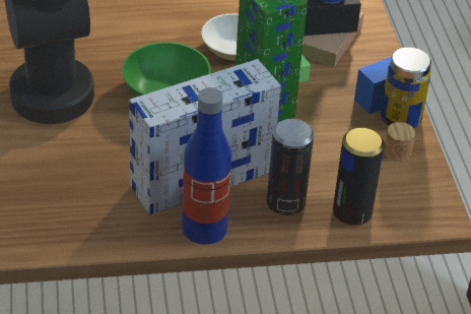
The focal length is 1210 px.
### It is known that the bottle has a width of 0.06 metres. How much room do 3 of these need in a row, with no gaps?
0.18 metres

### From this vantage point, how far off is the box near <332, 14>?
about 1.91 metres

